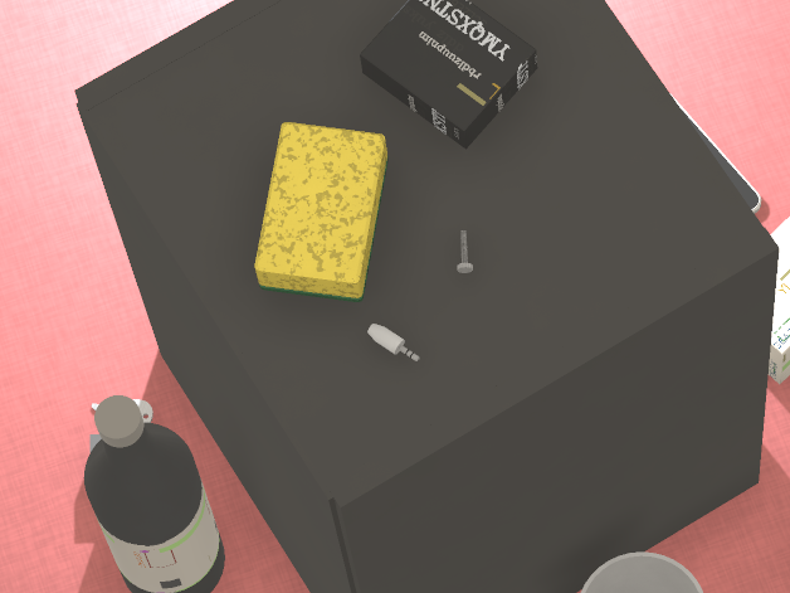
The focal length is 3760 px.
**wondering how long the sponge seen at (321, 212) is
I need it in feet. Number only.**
0.3

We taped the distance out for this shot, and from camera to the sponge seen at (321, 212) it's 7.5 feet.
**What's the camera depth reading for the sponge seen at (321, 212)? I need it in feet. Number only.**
7.5

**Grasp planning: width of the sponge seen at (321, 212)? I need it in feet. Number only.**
0.2

